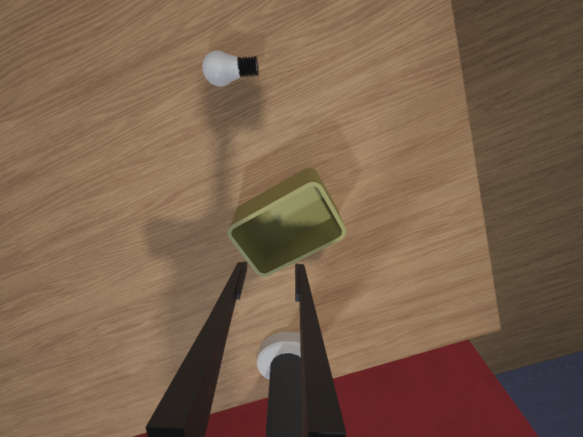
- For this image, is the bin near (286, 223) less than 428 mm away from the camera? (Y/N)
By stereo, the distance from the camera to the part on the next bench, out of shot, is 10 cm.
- Y
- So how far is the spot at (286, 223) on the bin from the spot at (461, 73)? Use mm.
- roughly 232 mm
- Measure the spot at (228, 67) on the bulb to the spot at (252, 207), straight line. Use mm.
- roughly 129 mm
